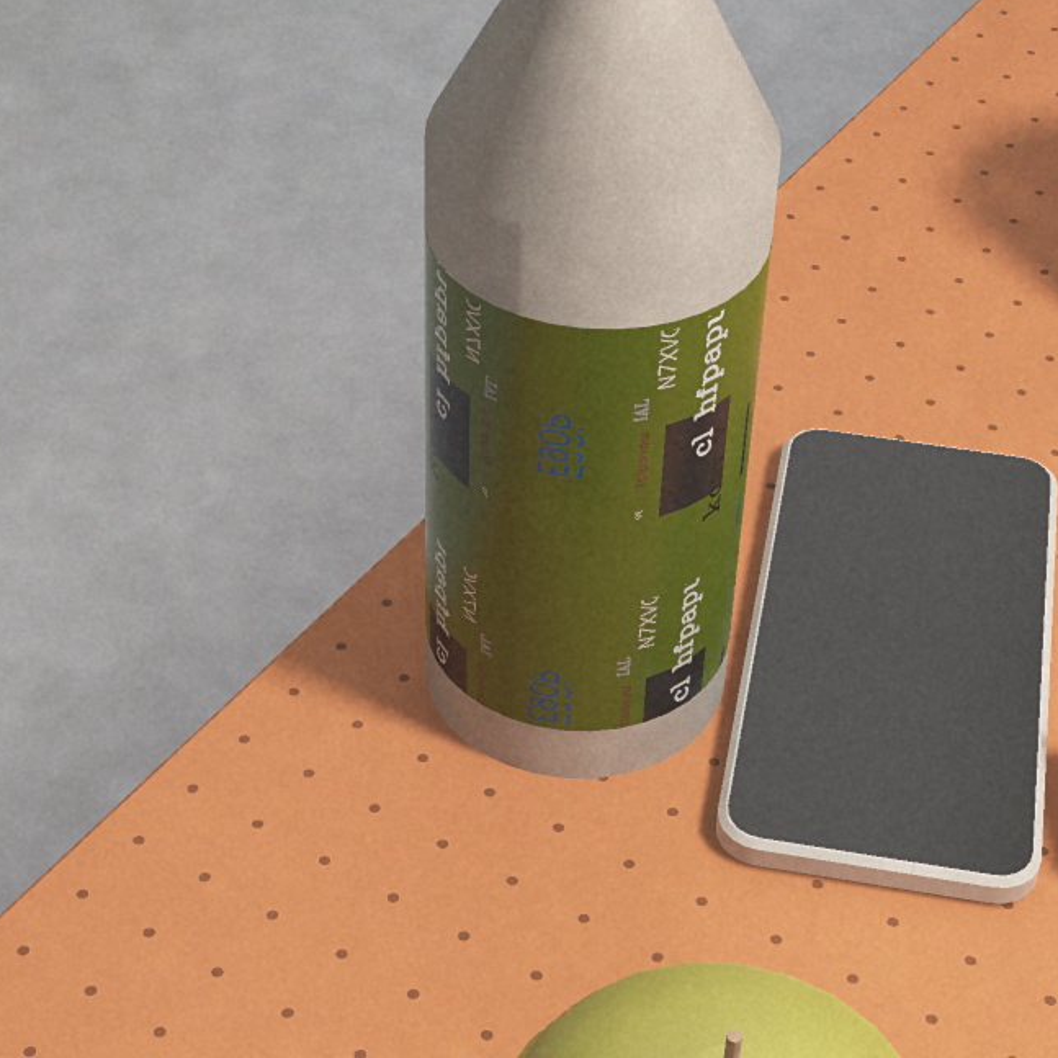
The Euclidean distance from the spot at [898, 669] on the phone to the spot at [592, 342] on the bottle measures 13.7 cm.
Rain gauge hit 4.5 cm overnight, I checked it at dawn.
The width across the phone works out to 6.8 cm.
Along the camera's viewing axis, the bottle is 46.7 cm out.
